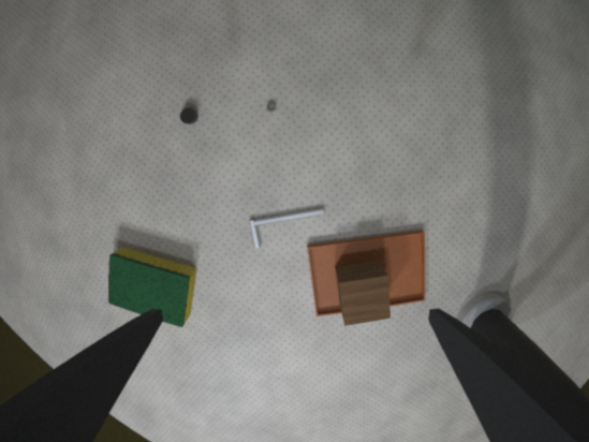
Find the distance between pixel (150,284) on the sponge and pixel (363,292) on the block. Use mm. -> About 248 millimetres apart.
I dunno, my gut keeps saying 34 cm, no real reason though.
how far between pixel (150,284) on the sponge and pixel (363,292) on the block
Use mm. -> approx 248 millimetres
